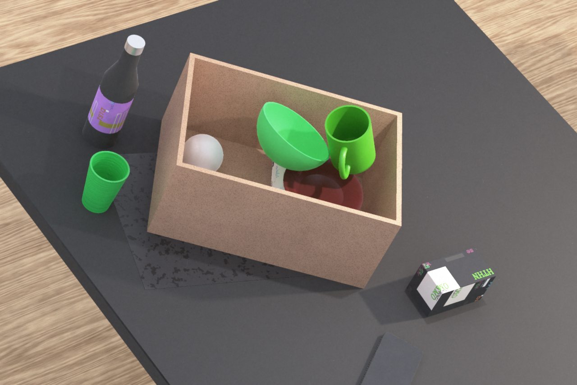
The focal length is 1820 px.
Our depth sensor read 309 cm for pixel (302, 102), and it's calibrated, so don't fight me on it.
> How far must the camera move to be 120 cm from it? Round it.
189 cm
